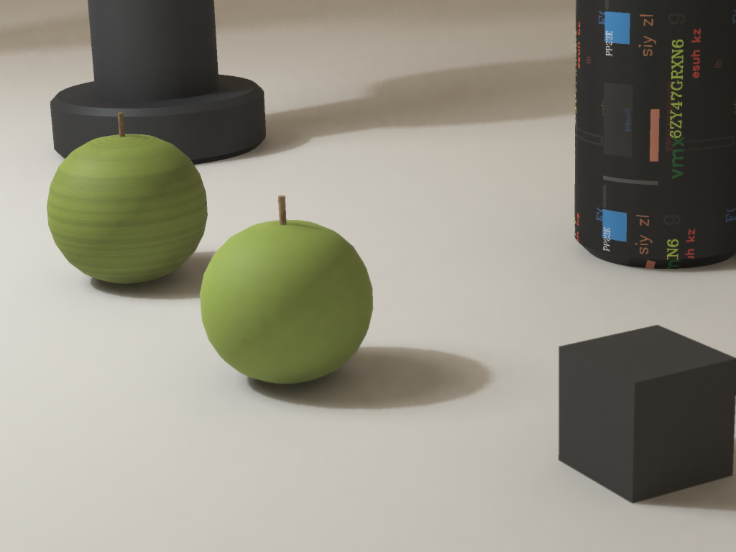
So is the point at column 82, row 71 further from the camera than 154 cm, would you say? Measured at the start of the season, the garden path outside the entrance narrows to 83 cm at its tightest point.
No.
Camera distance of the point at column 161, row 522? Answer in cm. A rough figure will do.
46 cm.
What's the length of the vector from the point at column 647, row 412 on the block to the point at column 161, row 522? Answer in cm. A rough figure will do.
14 cm.
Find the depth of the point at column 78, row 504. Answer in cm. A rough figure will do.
47 cm.
